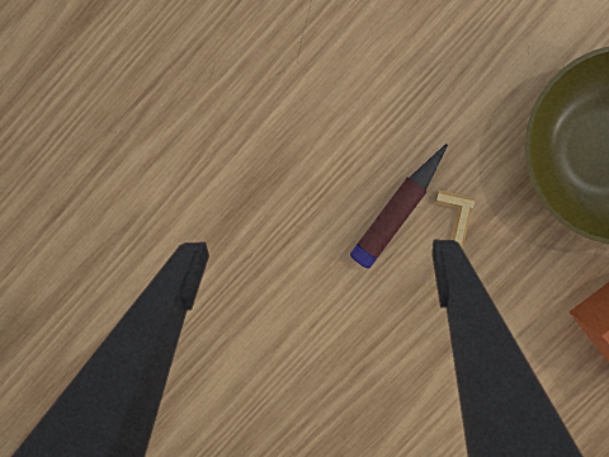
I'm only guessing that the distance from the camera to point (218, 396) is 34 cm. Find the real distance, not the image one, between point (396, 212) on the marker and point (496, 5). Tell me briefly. Straight line: 15 cm.
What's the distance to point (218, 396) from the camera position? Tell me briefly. Roughly 37.5 cm.
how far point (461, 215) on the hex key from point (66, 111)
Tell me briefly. ~27.7 cm
